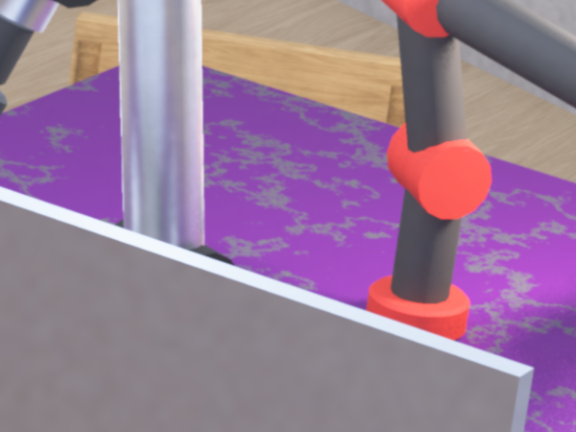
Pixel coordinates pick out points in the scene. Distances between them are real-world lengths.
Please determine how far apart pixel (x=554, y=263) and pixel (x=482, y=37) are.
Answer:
About 1.5 feet.
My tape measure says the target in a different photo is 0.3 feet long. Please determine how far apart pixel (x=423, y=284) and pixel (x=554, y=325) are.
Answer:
About 0.5 feet.
